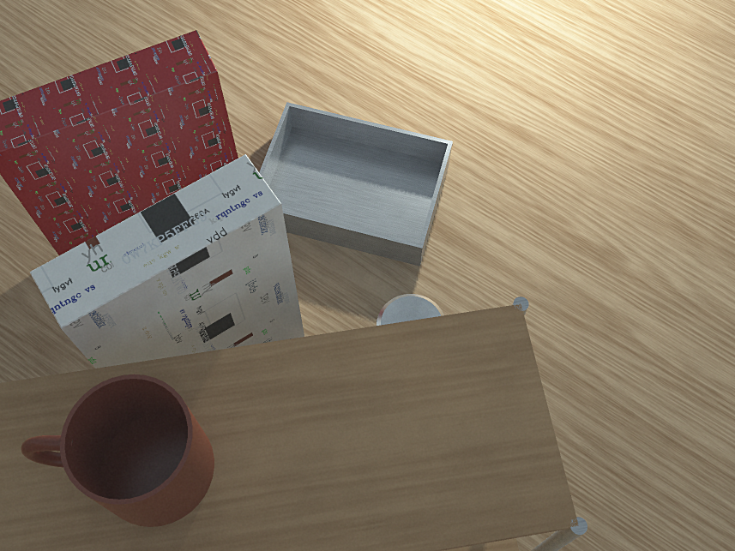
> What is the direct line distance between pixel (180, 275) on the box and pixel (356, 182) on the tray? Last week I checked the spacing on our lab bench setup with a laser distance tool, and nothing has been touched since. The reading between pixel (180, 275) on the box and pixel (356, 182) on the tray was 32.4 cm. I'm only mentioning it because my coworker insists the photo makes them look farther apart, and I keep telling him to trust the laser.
32.4 cm
